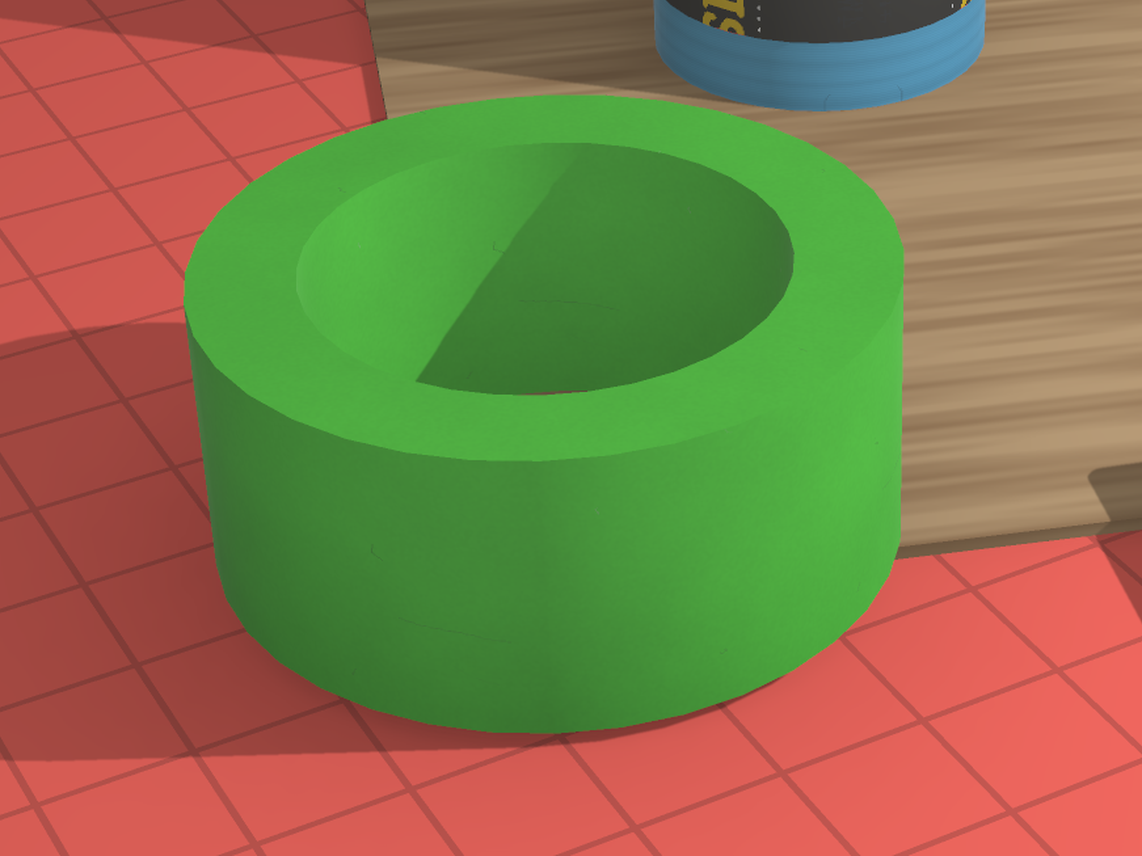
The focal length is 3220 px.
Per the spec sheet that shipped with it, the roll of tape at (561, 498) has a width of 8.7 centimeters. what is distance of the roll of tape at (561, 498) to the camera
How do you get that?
True span ~ 8.7 cm (as stated)
Edge pixels: (197, 409), (901, 418)
Apparent span = sqrt((901 - 197)**2 + (418 - 409)**2) = 704 px
Depth = focal length * true span / apparent span = 3220 * 8.7 / 704 = 39.8 cm
